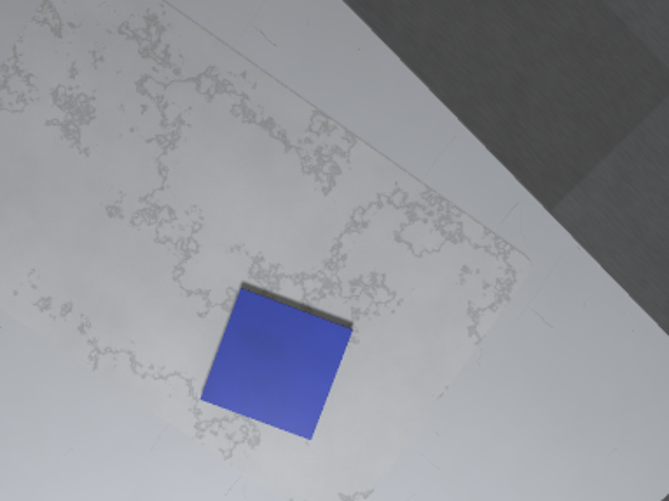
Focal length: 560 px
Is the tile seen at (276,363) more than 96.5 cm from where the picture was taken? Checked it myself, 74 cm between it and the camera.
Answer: No
